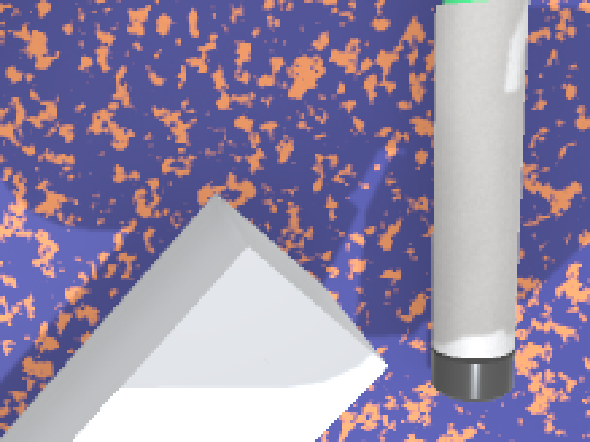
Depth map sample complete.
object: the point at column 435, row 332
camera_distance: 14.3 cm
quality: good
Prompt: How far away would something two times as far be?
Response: 28.6 cm.

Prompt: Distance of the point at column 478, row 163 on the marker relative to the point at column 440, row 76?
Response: 1.3 cm.

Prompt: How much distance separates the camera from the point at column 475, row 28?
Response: 12.9 cm.

